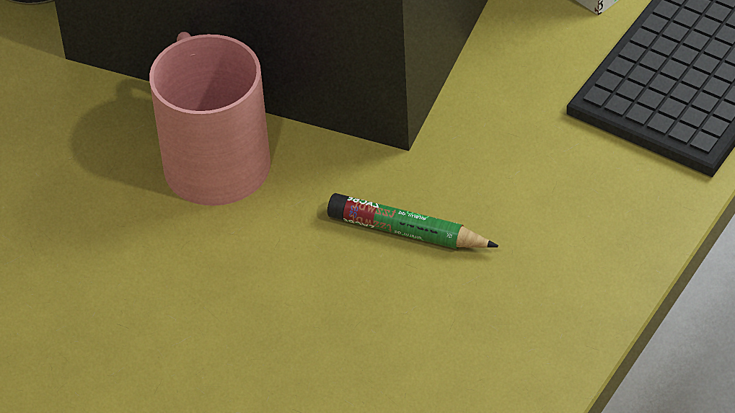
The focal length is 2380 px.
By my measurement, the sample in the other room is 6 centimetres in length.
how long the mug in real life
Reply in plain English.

My estimate is 13 centimetres.

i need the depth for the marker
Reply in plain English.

Close to 178 centimetres.

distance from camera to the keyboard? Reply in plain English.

Roughly 192 centimetres from the viewpoint.

